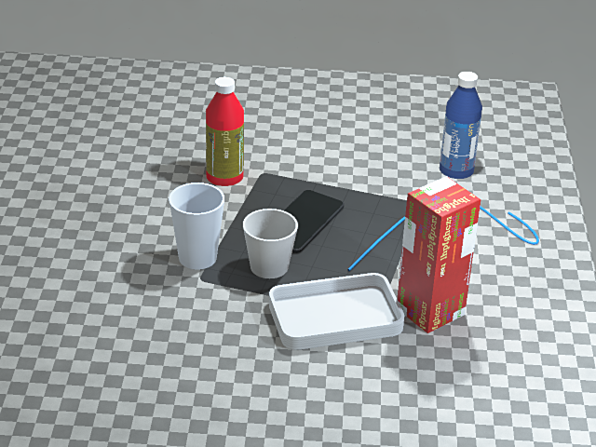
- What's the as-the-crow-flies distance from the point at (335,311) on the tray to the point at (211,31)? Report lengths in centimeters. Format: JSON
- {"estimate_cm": 241}
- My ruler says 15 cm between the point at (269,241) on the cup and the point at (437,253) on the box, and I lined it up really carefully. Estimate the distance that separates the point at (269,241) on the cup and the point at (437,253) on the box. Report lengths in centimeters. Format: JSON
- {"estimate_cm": 15}
